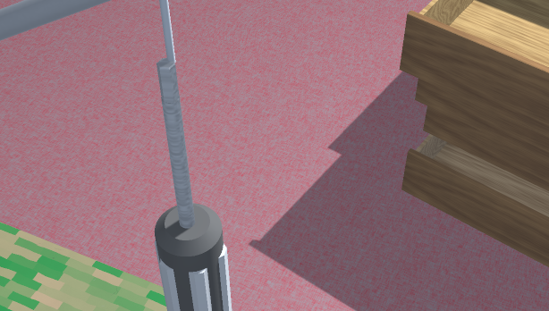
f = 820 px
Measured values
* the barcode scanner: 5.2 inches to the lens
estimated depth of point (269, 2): 96 inches.
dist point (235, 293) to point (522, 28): 31 inches.
